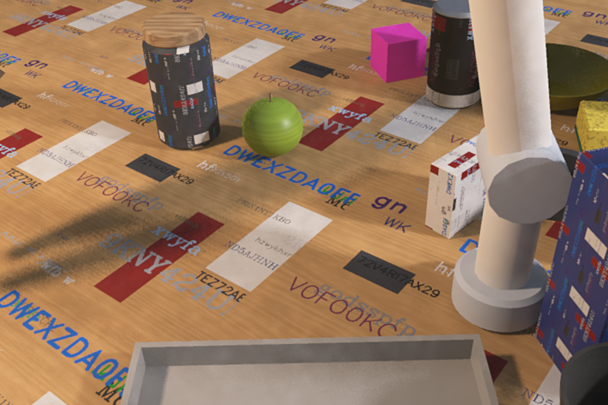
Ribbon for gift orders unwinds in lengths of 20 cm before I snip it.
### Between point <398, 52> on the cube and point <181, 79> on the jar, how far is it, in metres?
0.3

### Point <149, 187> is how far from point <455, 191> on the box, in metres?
0.321

